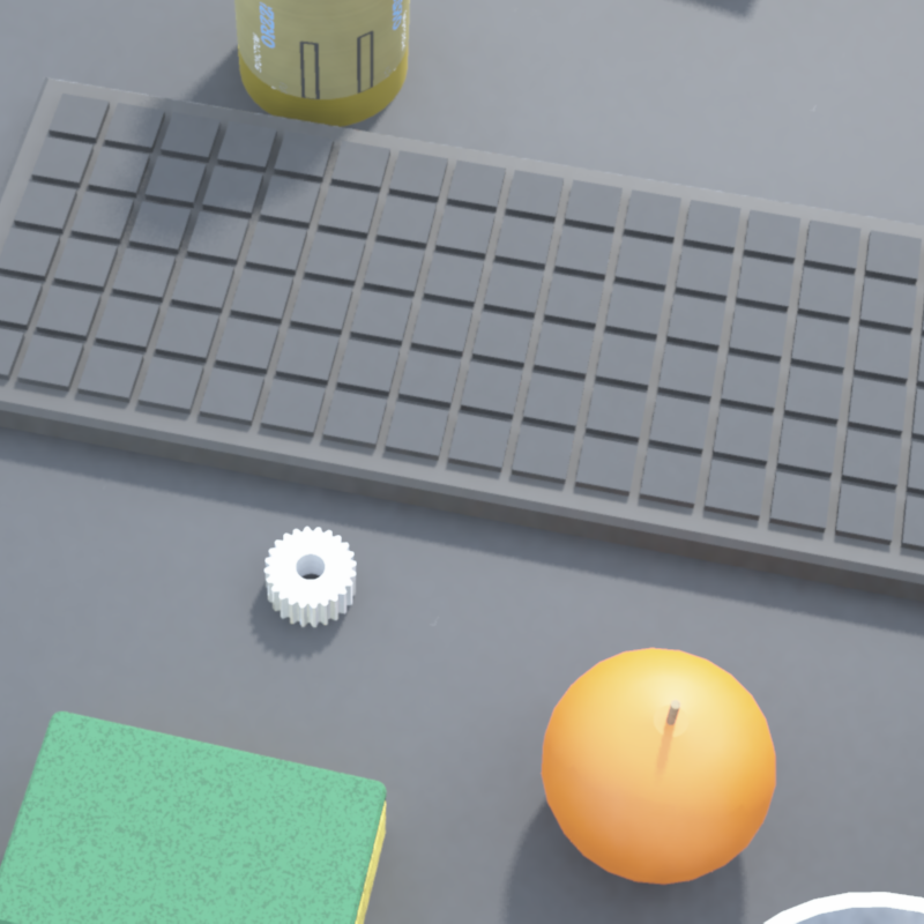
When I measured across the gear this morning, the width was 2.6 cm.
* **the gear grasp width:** 2.6 cm
